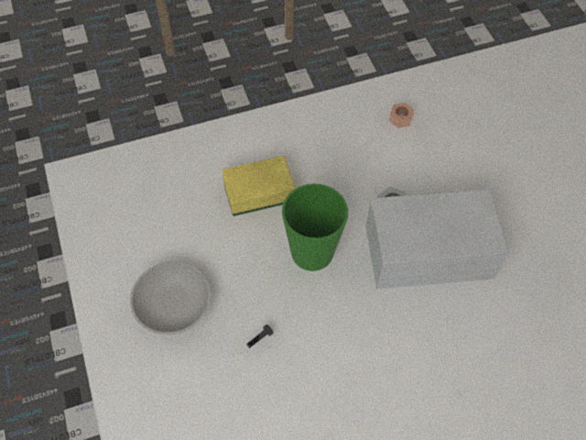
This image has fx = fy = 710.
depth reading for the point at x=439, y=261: 87.2 cm
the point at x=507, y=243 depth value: 96 cm
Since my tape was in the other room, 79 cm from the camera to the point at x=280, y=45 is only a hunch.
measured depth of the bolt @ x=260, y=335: 87.5 cm
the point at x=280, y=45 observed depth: 225.5 cm
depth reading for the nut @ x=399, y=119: 104.7 cm
